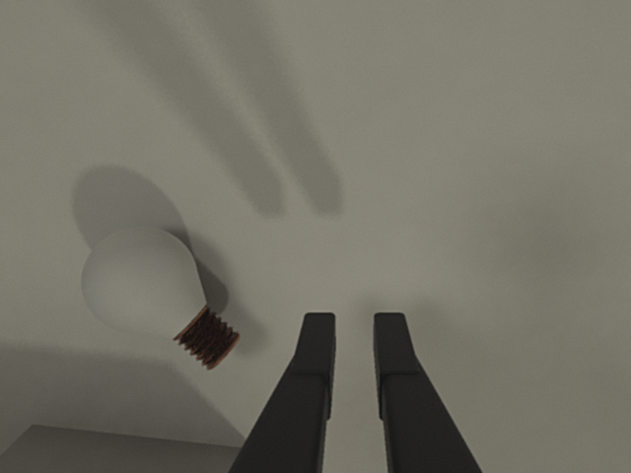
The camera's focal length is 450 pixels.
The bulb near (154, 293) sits 14 centimetres from the camera.
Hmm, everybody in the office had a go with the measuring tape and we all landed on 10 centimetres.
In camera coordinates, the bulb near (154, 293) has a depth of 10 centimetres.
